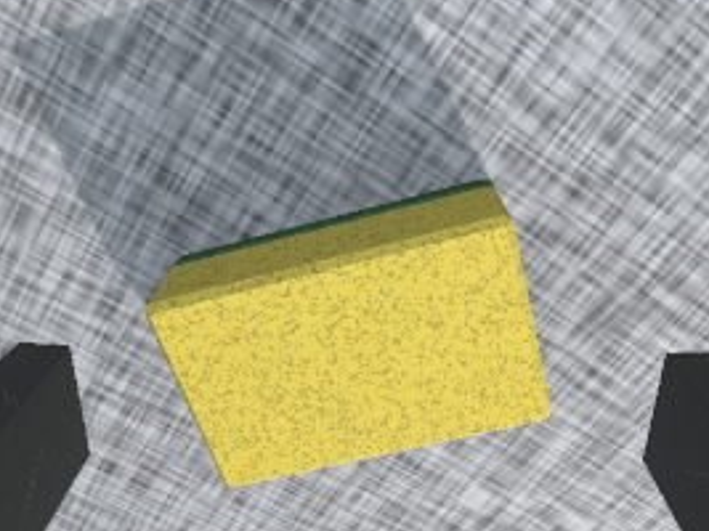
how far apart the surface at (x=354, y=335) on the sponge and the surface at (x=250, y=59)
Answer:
73 mm
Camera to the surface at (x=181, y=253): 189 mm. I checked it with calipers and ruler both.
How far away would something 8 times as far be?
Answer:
1512 mm
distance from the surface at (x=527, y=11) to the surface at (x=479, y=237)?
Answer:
57 mm
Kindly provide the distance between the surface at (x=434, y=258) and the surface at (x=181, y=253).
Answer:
75 mm
